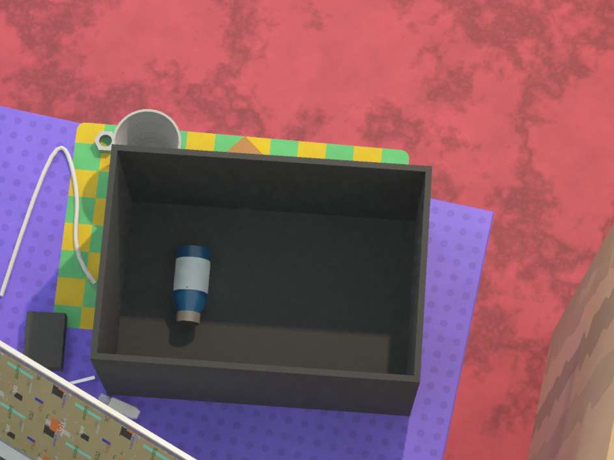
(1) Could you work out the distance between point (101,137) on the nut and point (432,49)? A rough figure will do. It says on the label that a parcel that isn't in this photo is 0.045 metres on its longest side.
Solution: roughly 0.9 metres
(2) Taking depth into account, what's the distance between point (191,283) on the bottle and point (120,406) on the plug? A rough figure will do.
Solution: Somewhere around 0.2 metres.
